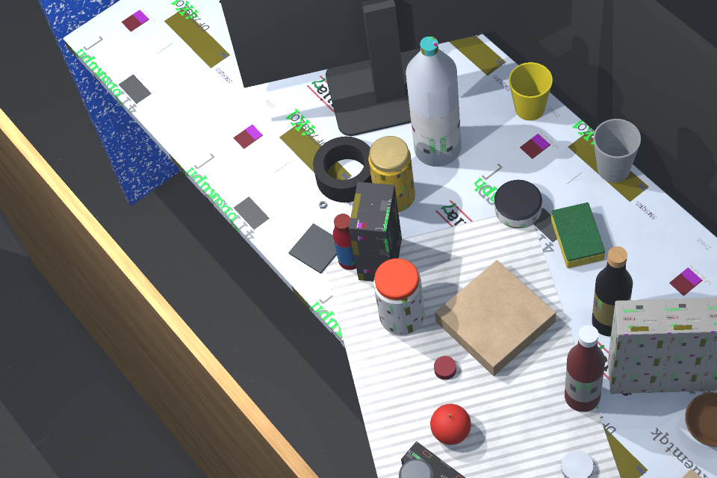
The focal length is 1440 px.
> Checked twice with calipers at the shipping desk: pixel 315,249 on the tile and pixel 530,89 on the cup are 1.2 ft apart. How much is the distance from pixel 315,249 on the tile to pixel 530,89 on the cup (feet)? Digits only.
1.2
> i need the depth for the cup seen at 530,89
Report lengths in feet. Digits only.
6.4
